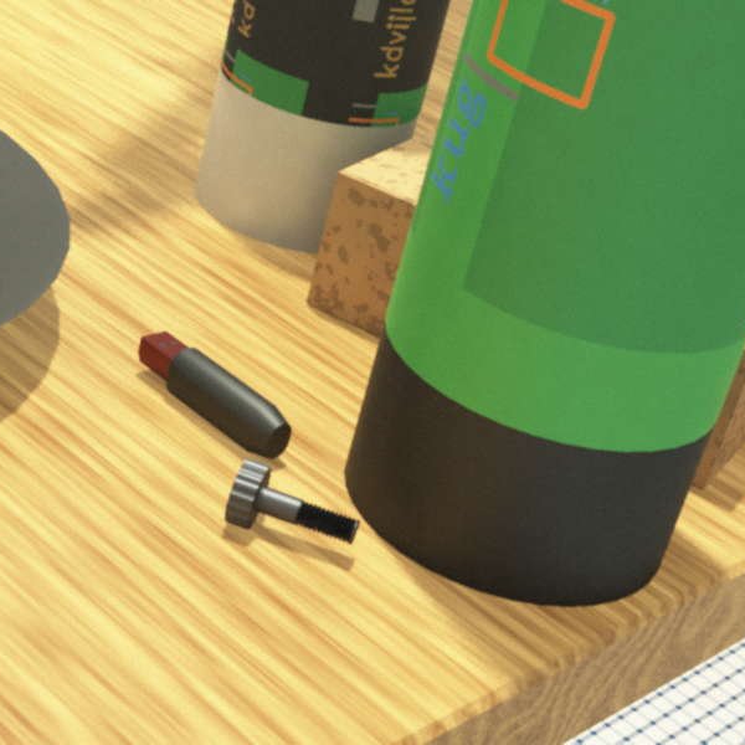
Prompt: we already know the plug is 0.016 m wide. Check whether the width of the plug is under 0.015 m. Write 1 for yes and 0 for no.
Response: 0

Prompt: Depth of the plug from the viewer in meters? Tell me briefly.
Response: 0.536 m from the camera.

